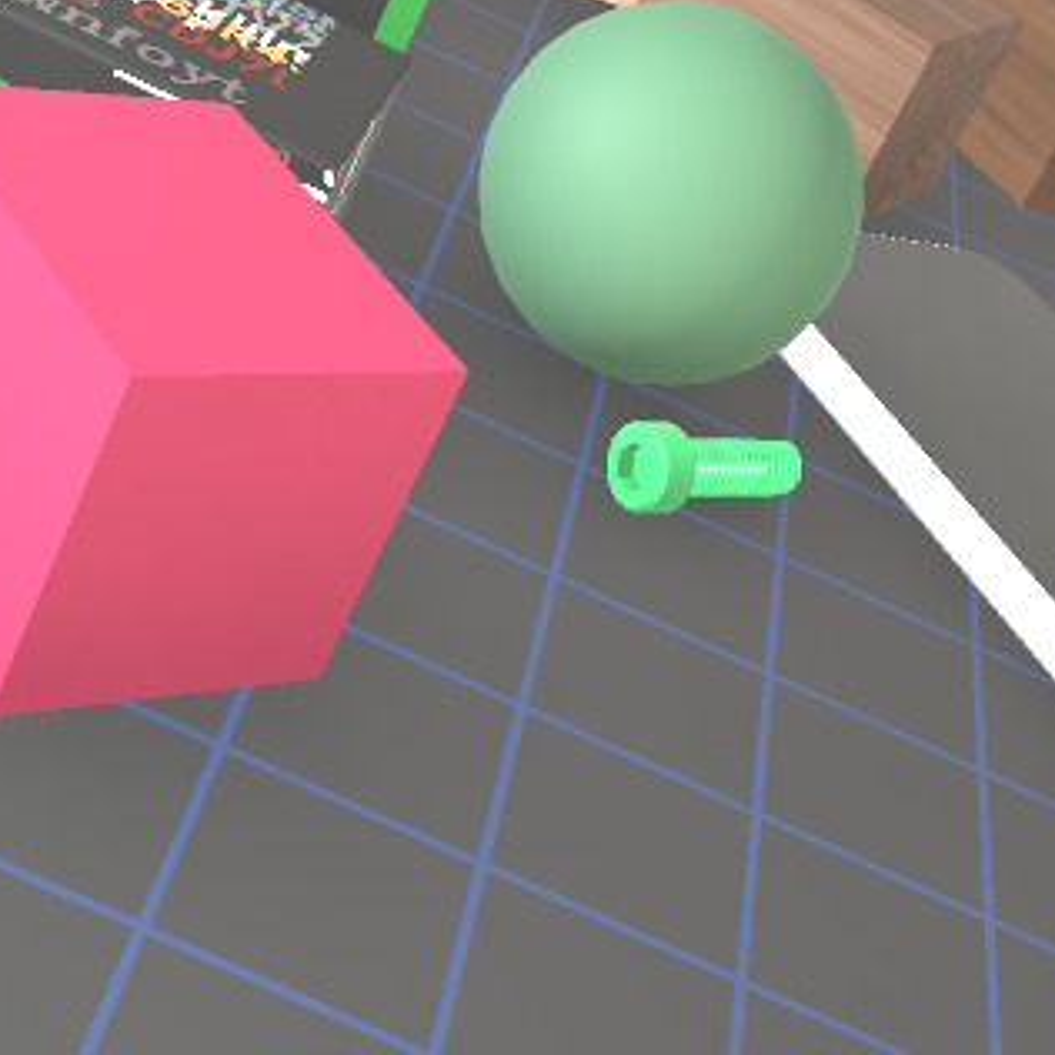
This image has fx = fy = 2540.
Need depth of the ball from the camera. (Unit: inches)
It's roughly 13.7 inches from the lens.

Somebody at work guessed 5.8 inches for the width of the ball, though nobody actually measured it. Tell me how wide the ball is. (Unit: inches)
Around 2.2 inches, I'd say.

